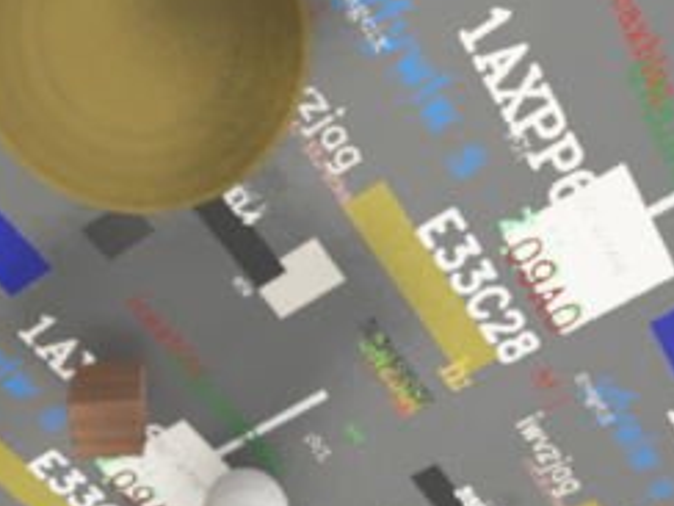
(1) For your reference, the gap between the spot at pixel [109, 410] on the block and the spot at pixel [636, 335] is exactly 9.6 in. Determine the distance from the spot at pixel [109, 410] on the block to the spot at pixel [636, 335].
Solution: 9.6 in
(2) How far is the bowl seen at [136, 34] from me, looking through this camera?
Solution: 12.6 in
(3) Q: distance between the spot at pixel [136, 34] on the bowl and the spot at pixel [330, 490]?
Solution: 9.8 in
